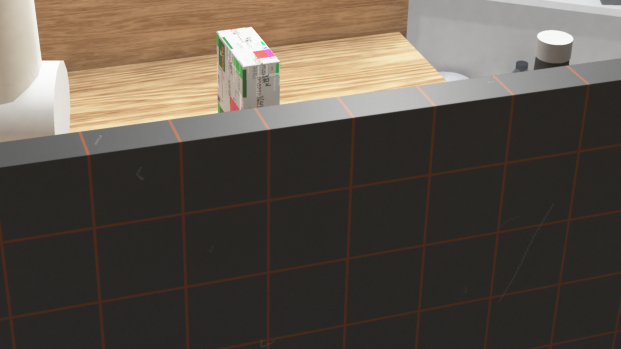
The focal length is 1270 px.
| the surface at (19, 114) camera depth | 1.174 meters |
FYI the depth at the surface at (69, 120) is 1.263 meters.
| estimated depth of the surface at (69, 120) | 1.263 meters |
